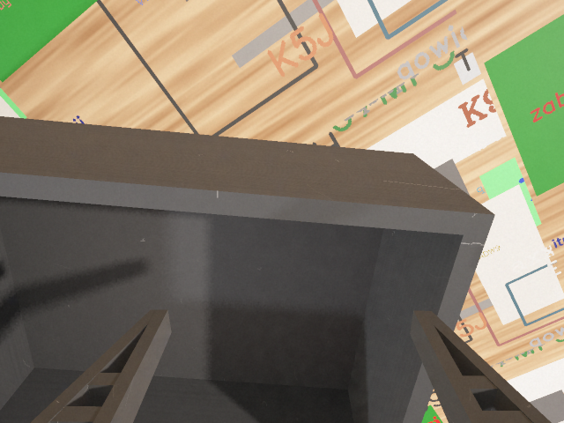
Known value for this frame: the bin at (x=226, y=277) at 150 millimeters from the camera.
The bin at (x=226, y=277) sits 150 millimeters from the camera.
